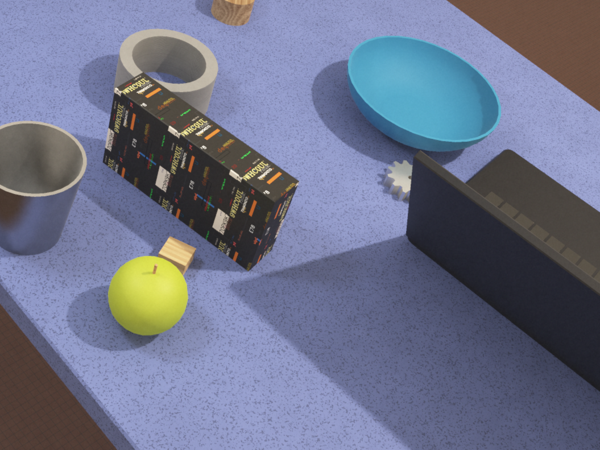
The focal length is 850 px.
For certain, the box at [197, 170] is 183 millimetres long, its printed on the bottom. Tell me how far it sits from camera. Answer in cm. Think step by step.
Real size ≈ 18.3 cm, as given
Edges: (111, 112), (279, 230)
Size in the image = √((279 − 111)² + (230 − 112)²) = 205 px
Depth = focal length × real size ÷ size in the image = 850 × 18.3 ÷ 205 = 75.9 cm
